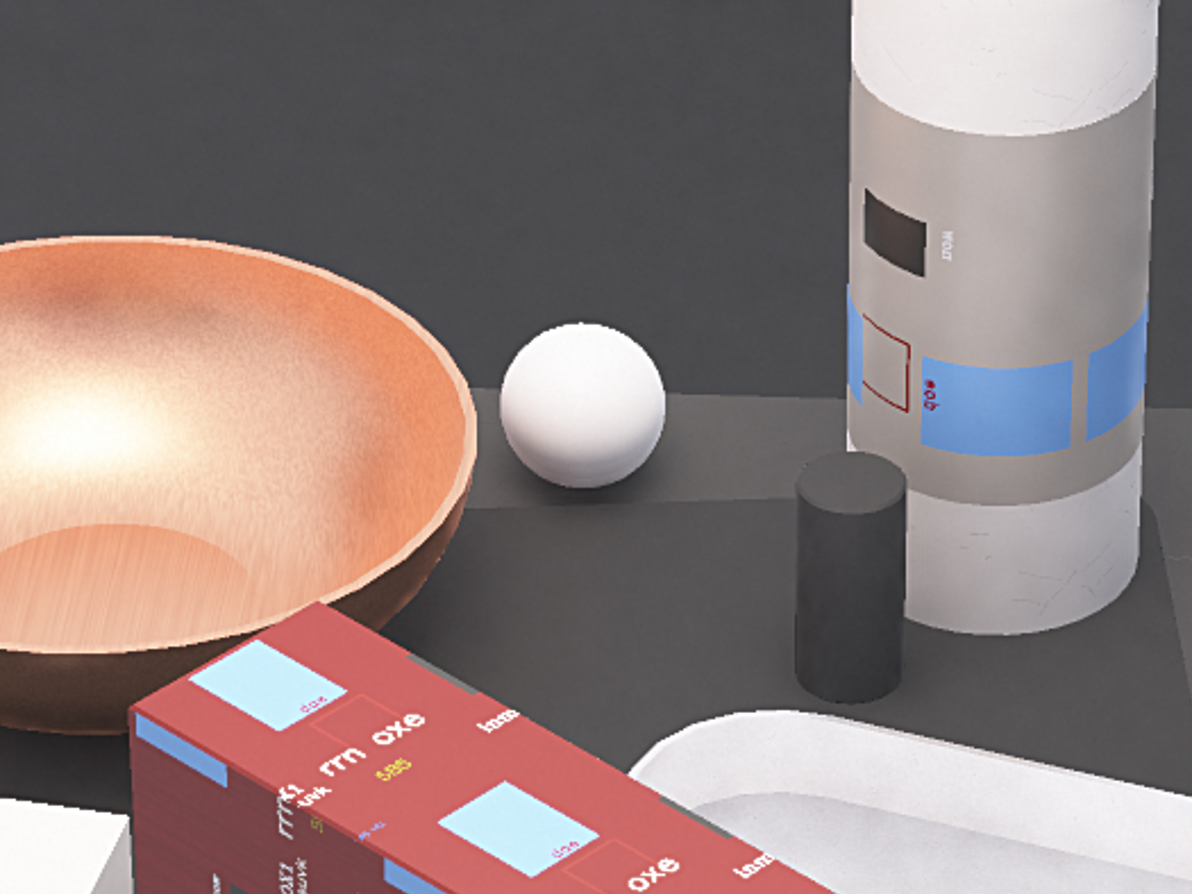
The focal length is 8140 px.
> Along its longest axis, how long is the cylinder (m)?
around 0.06m
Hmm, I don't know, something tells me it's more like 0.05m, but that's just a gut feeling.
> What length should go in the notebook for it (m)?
around 0.06m
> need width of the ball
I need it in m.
around 0.04m
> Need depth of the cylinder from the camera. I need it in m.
around 2.04m
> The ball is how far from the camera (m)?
around 2.1m
